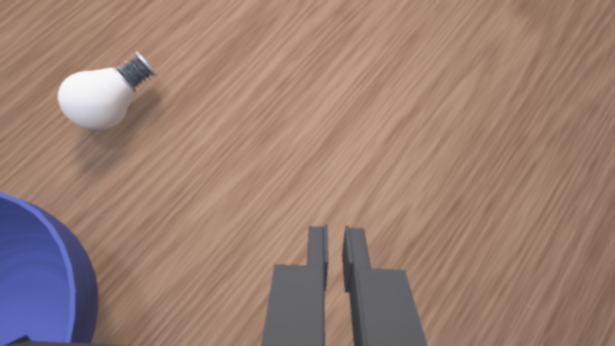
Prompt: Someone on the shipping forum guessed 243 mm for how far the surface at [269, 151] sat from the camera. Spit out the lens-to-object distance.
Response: Looks like 273 mm.

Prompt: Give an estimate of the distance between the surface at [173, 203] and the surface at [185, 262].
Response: roughly 53 mm

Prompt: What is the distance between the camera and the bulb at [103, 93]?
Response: It's about 248 mm away.

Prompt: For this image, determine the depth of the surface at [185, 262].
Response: That's 246 mm.

